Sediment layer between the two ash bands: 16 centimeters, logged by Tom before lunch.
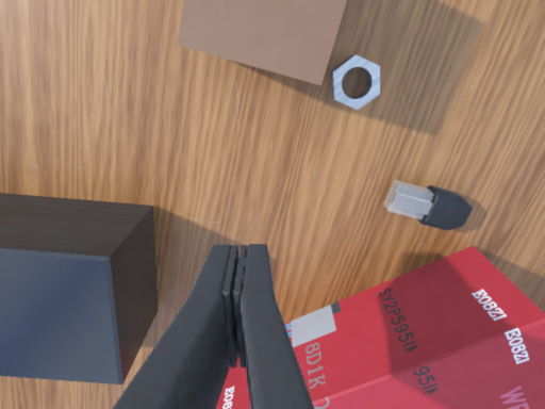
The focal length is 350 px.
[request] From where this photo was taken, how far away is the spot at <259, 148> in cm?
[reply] 14.1 centimeters
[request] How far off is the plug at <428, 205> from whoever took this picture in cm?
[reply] 13.7 centimeters
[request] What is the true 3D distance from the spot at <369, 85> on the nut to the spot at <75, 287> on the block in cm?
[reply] 12.1 centimeters
